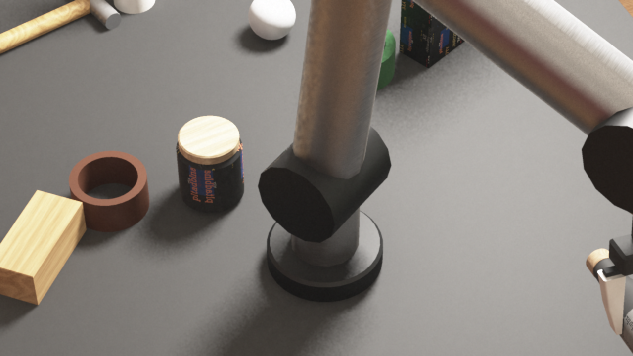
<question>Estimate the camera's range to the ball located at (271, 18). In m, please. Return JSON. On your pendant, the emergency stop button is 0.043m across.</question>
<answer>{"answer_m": 2.27}</answer>
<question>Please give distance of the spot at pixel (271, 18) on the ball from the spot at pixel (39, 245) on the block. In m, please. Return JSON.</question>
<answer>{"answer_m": 0.51}</answer>
